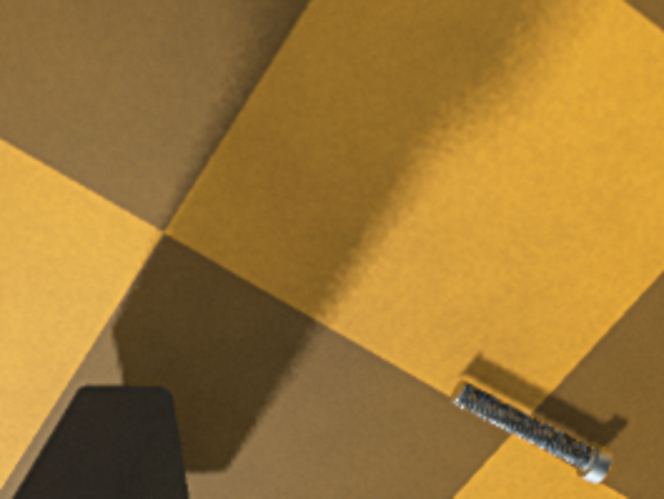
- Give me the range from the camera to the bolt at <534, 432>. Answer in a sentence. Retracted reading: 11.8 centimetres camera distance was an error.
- In camera coordinates, the bolt at <534, 432> has a depth of 11.2 centimetres.
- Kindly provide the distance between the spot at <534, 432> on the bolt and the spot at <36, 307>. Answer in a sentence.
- The distance from the spot at <534, 432> on the bolt to the spot at <36, 307> is 5.8 centimetres.
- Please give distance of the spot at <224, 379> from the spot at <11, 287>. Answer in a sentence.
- The vector from the spot at <224, 379> to the spot at <11, 287> has a length of 2.5 centimetres.
